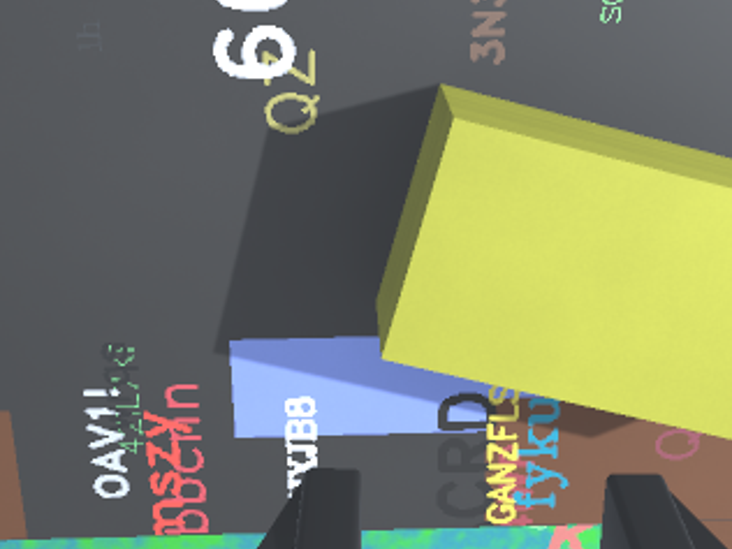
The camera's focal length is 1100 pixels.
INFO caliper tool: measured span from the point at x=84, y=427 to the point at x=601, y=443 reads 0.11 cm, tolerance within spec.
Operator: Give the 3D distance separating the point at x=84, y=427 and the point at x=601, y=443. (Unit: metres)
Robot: It looks closer to 0.109 metres, so I'd double-check that 0.11 cm.
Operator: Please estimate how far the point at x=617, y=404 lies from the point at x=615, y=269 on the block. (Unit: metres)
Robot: It comes to 0.027 metres.
